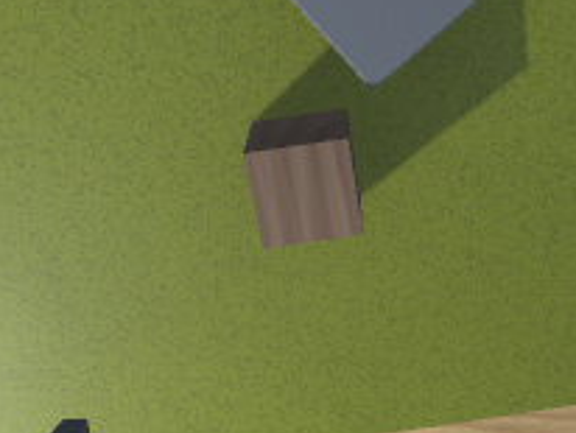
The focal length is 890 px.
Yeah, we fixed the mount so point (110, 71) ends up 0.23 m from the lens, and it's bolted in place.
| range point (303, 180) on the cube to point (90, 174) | 0.06 m |
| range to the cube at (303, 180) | 0.21 m |
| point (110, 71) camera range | 0.23 m |
